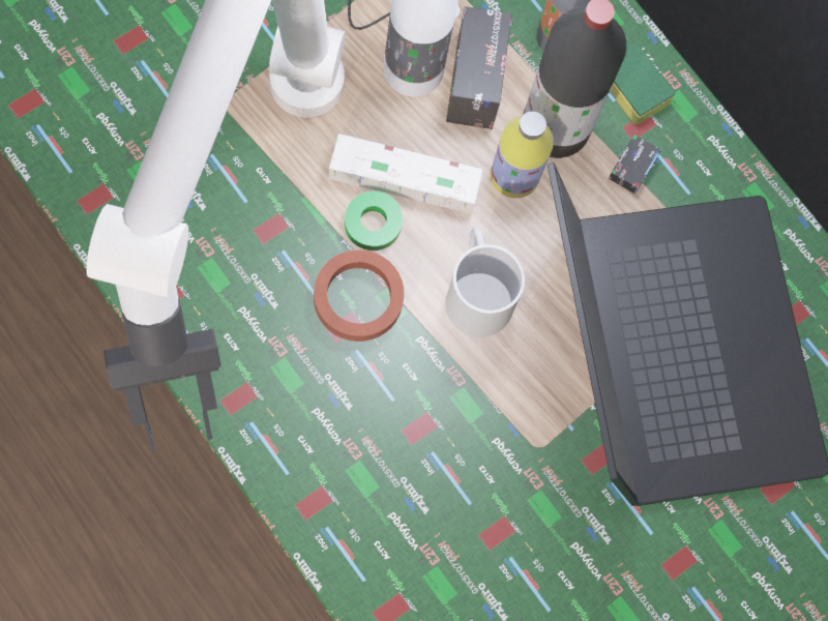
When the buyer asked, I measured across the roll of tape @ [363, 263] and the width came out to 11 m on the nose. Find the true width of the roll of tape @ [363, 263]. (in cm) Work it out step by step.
11 m can't be right, so I'll go by the picture.
Distance from the camera ≈ 198.6 cm
Endpoints: (314, 295), (404, 295)
Span in the image = 404 − 314 = 90 px
Focal length ≈ 1680 px
Real span = distance from the camera × span in the image ÷ focal length = 198.6 × 90 ÷ 1680 = 10.6 cm
